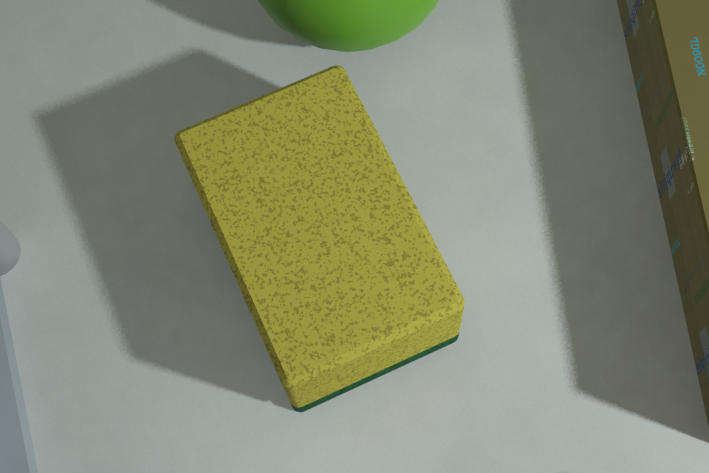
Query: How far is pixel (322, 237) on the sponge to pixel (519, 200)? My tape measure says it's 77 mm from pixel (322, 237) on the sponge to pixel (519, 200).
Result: 77 mm.
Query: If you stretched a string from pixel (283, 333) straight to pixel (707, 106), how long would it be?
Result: ~143 mm.
